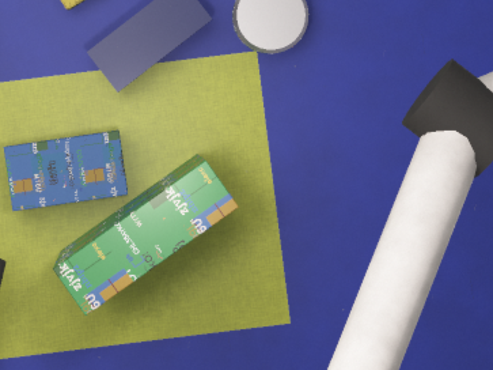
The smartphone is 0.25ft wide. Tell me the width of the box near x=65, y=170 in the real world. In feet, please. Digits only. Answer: 0.2
